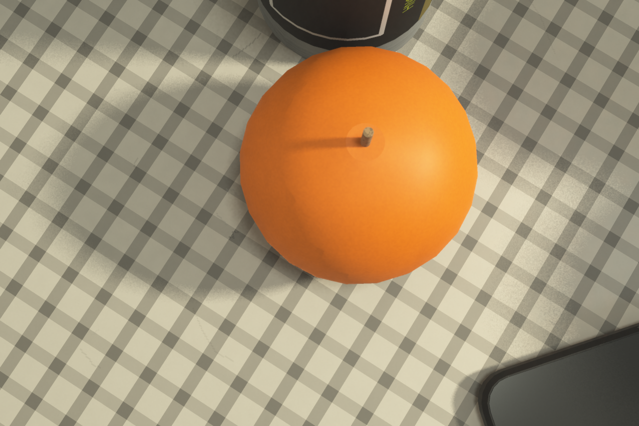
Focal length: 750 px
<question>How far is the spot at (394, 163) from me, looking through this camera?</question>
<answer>roughly 0.182 m</answer>
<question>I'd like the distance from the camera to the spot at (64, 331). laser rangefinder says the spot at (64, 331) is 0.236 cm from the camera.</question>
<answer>That 0.236 cm doesn't fit this picture. I'd estimate 0.236 m.</answer>
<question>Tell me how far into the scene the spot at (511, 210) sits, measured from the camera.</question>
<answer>roughly 0.242 m</answer>
